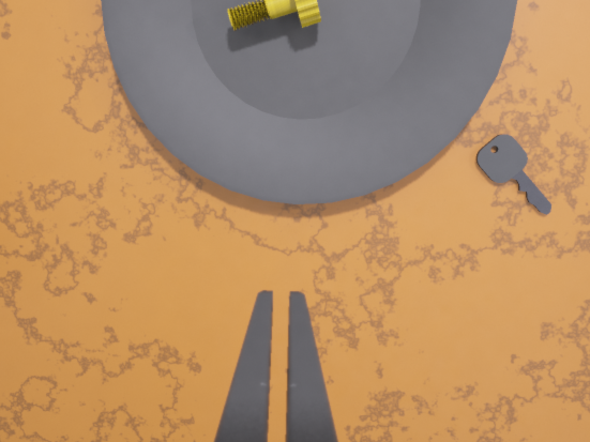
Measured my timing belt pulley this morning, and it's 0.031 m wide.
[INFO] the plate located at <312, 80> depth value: 0.318 m
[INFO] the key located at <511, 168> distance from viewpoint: 0.321 m
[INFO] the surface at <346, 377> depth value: 0.35 m
